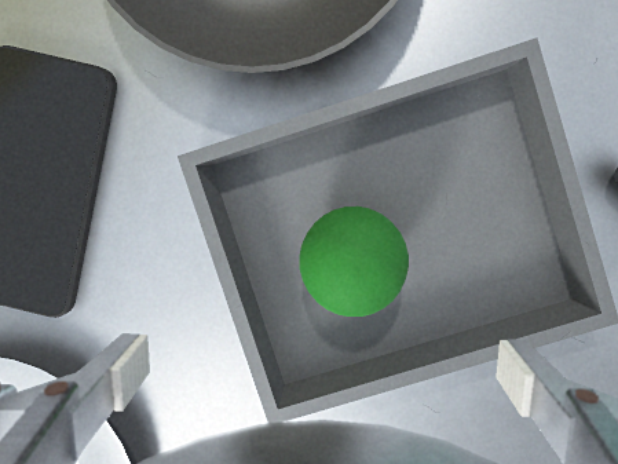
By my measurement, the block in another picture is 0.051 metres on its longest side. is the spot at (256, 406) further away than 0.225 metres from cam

yes

